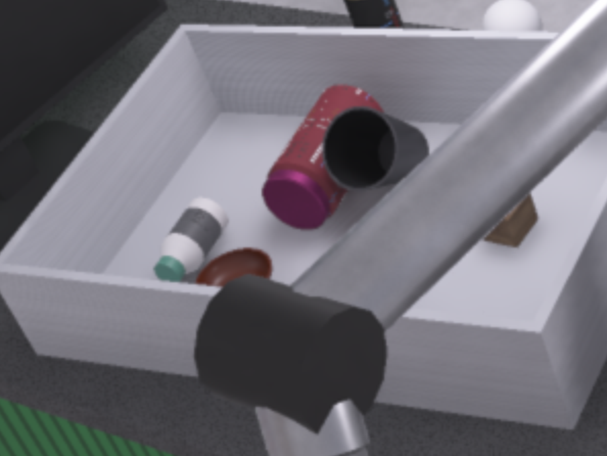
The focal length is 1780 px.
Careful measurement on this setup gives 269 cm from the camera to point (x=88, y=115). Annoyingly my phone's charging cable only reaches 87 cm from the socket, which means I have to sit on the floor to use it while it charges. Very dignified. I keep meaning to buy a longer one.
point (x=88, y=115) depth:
269 cm.
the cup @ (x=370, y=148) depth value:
231 cm.
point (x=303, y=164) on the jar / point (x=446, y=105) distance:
23 cm.
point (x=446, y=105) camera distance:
235 cm.
